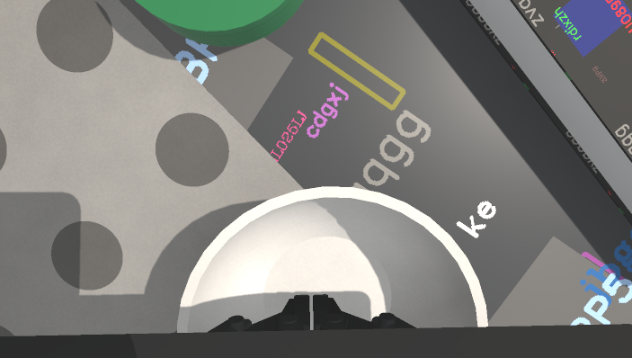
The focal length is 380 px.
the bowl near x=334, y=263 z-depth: 0.137 meters
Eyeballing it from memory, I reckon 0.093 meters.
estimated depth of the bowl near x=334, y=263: 0.137 meters
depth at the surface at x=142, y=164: 0.135 meters
